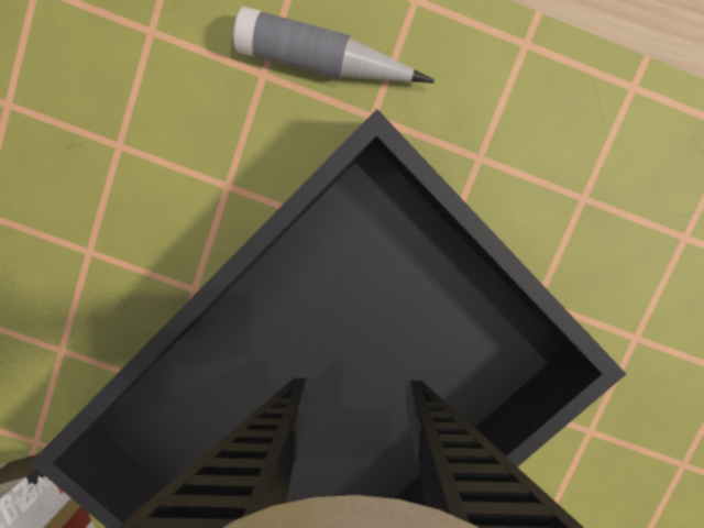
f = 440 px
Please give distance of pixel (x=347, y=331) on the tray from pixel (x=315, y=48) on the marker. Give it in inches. 5.3 inches.
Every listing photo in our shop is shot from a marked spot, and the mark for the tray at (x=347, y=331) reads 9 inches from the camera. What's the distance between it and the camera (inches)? 9 inches.
